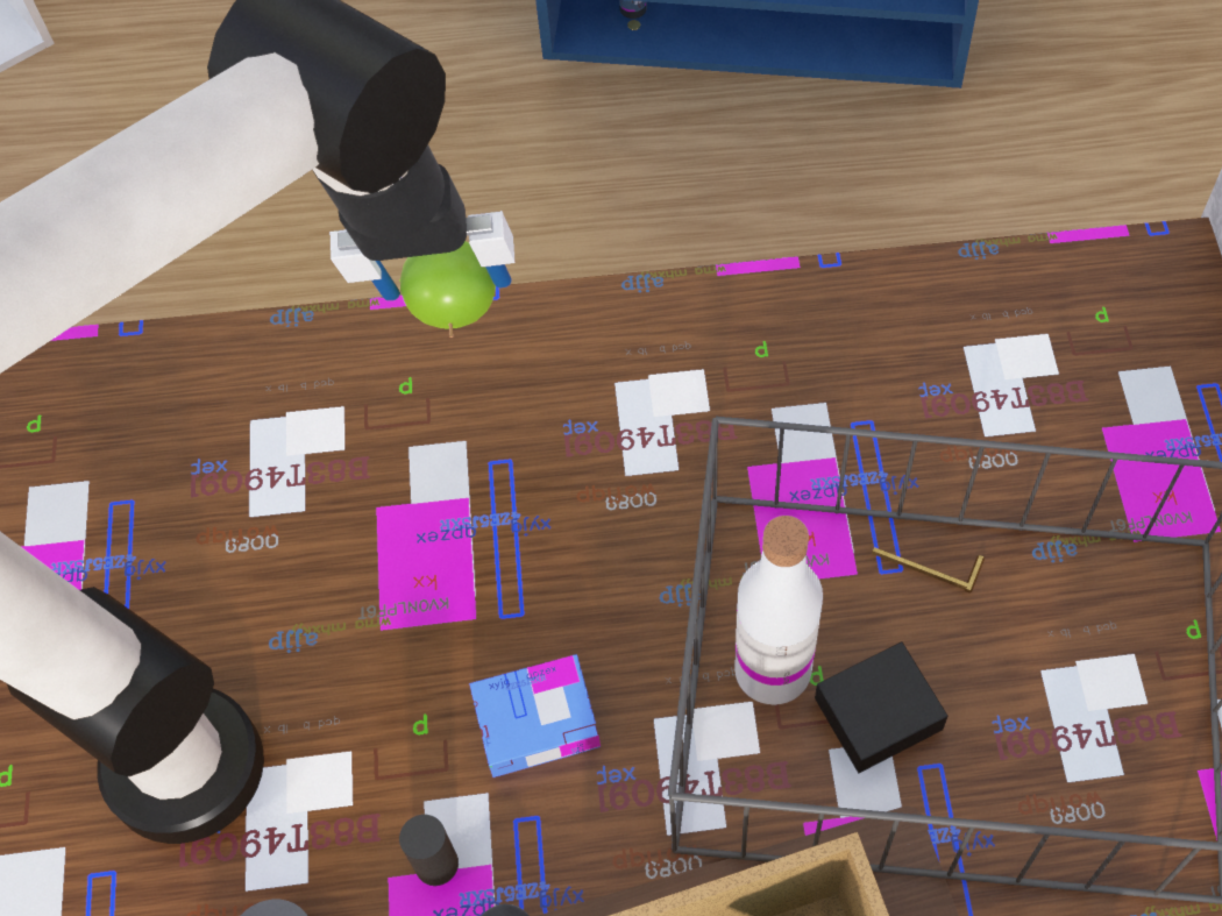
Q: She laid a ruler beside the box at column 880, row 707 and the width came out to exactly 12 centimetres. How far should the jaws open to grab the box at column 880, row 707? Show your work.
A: Real size ≈ 12.0 cm (as stated)
So the width is 12.0 cm.
